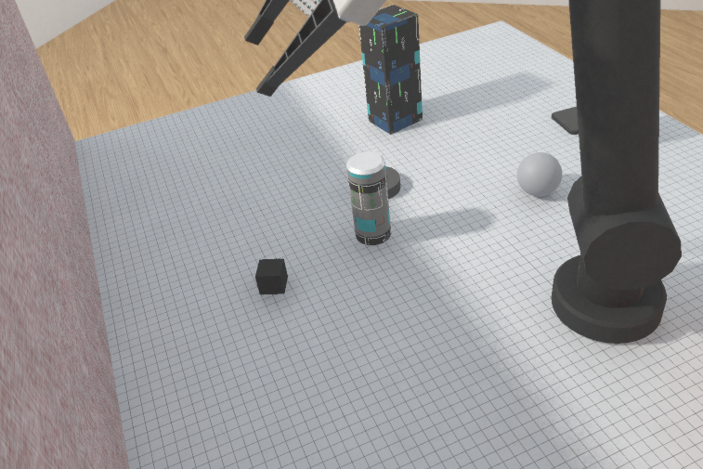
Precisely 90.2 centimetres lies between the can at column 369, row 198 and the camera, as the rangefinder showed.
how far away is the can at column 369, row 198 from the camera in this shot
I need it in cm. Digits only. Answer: 90.2
